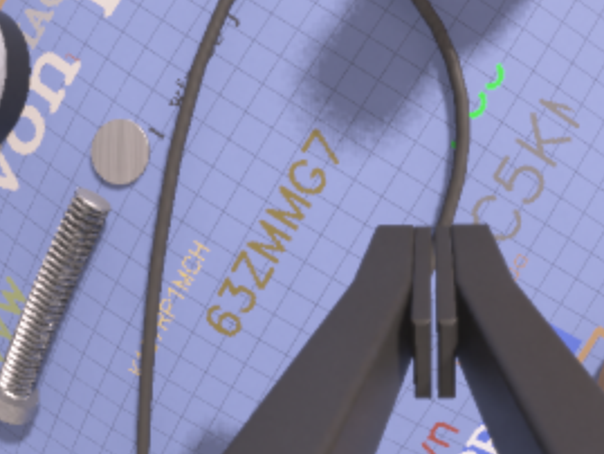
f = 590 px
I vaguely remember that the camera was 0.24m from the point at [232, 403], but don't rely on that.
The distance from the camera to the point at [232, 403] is 0.17m.
